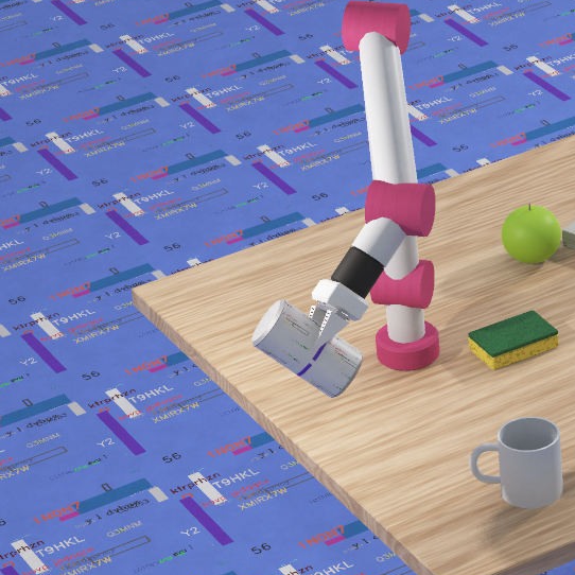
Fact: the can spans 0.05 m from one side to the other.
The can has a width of 0.05 m.
